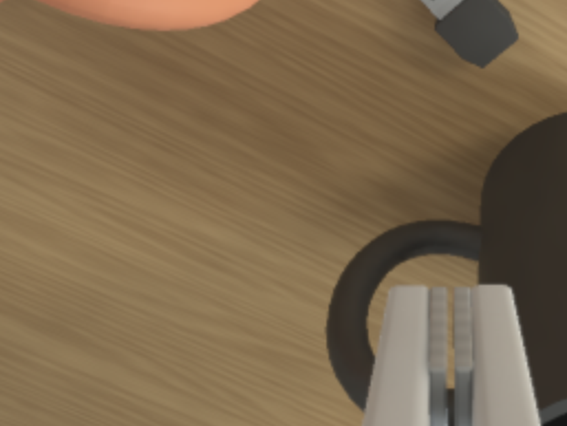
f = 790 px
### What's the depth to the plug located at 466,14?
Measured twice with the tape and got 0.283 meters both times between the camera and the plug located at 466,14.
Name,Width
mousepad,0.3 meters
0.283 meters.

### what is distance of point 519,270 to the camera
0.243 meters.

